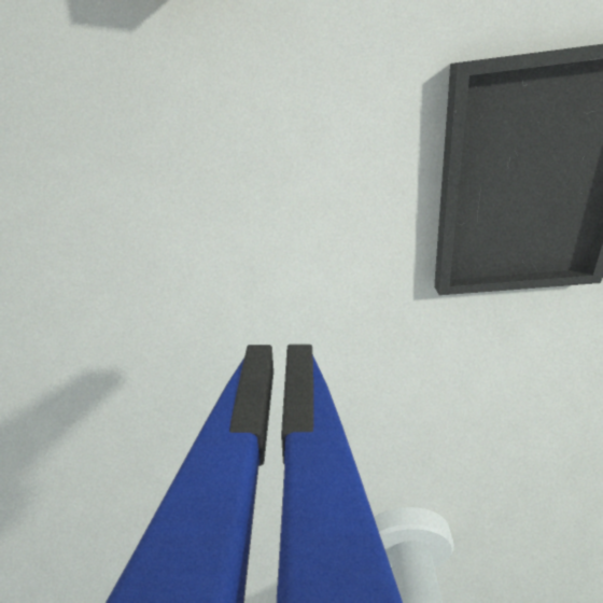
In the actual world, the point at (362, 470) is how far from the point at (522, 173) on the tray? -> ~27.9cm
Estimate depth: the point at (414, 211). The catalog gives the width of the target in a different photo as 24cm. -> ~23.1cm
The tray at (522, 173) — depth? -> ~21.5cm
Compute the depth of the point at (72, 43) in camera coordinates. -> ~19.5cm
